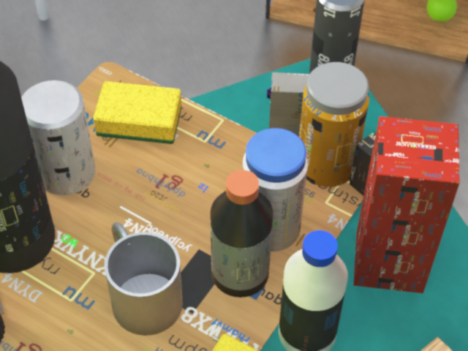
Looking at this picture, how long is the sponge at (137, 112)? That's around 9.3cm.
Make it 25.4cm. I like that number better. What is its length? Approximately 9.3cm.
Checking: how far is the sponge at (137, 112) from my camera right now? It's 109.2cm away.
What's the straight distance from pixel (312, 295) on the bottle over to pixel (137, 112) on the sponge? roughly 34.5cm
